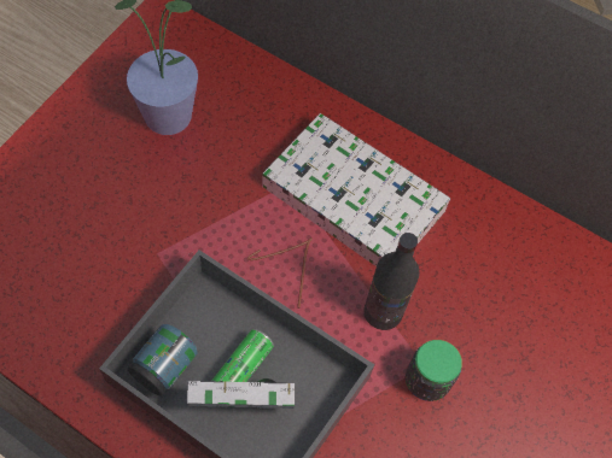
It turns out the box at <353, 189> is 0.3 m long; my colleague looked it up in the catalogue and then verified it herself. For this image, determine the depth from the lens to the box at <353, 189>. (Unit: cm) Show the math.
Physical size ≈ 30.0 cm (given)
Opposite edges: (289, 146), (421, 238)
Size in the image = sqrt((421 - 289)^2 + (238 - 146)^2) = 161 px
Focal length ≈ 860 px
Depth = focal length * physical size / size in the image = 860 * 30.0 / 161 = 160.2 cm
